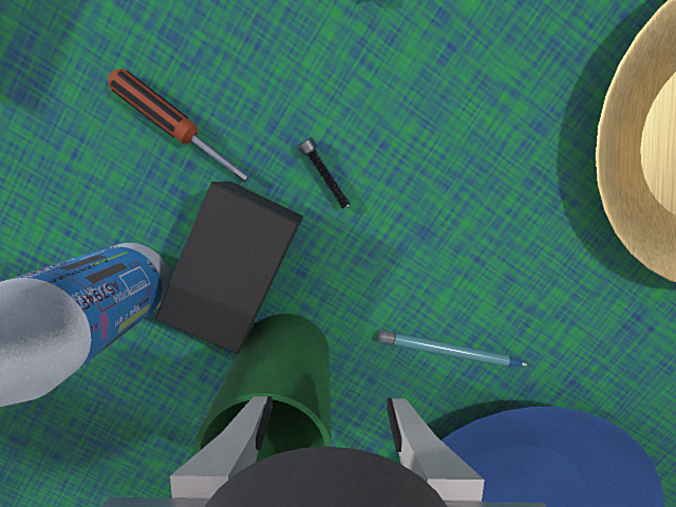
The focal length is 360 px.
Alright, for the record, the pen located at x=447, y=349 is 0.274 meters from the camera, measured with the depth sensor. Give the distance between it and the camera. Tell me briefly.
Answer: Depth: 0.274 meters.
